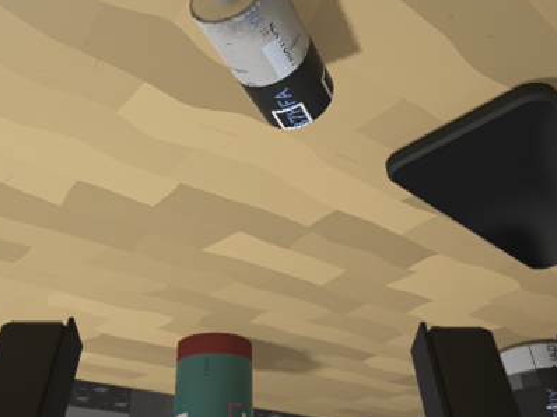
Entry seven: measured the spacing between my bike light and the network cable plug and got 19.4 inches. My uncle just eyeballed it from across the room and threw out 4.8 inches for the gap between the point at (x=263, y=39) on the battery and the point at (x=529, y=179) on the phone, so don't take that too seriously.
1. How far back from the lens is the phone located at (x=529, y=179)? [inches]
9.9 inches
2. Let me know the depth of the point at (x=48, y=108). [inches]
8.2 inches
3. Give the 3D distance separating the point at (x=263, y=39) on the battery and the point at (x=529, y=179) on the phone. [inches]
6 inches
